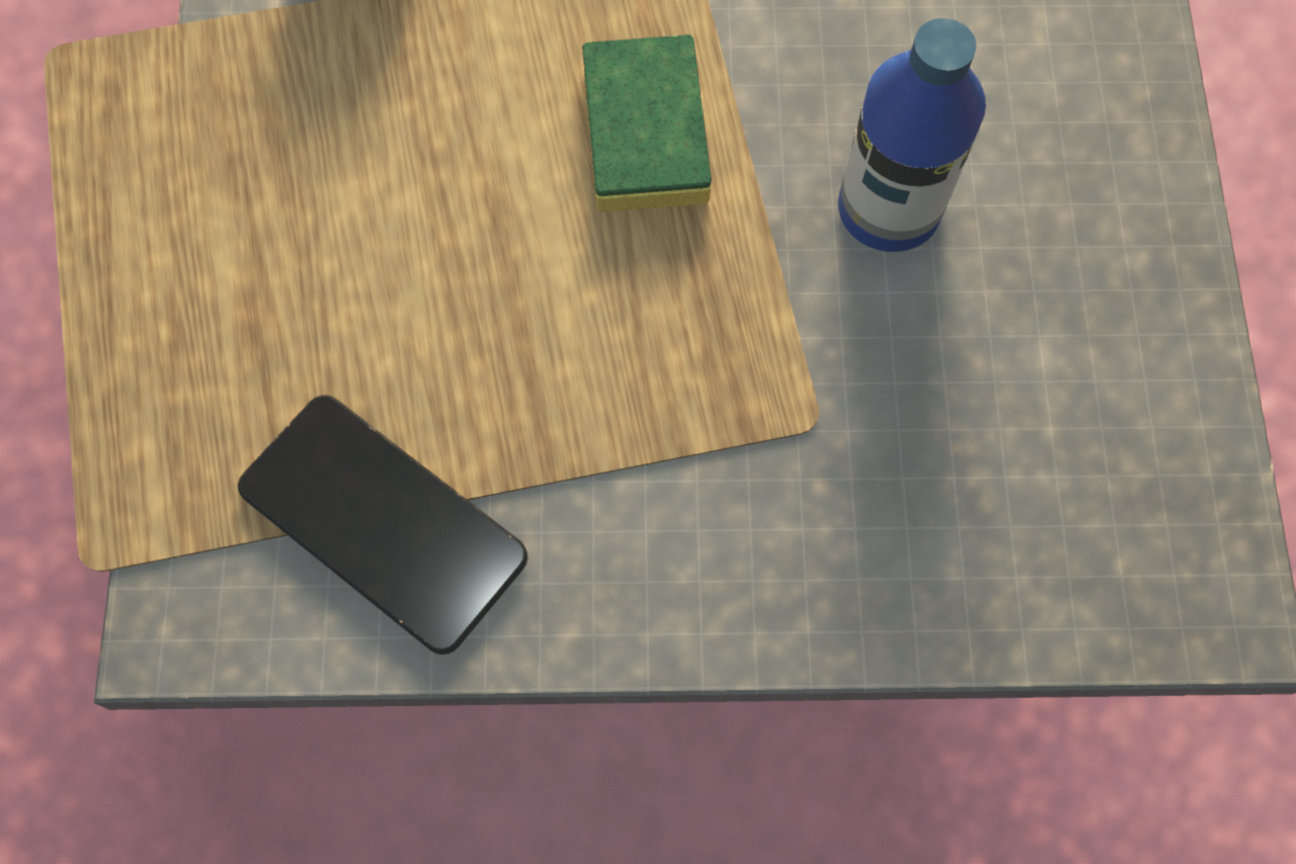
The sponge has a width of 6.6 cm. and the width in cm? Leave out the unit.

6.6

